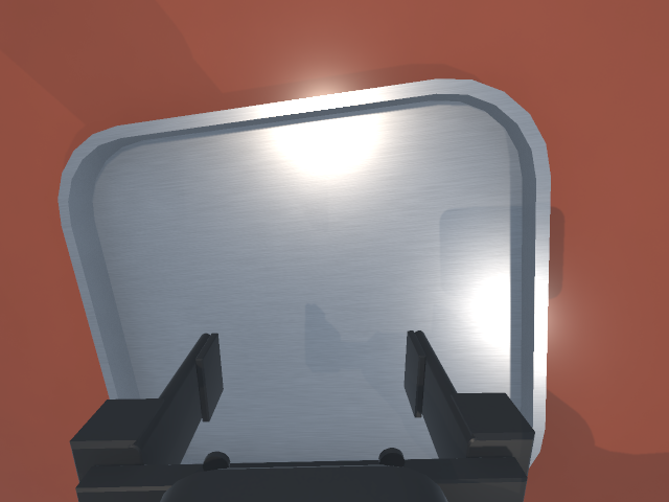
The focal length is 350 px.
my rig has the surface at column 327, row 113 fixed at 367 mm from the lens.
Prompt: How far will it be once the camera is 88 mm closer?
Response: Going by the figure you gave, it's 279 mm.

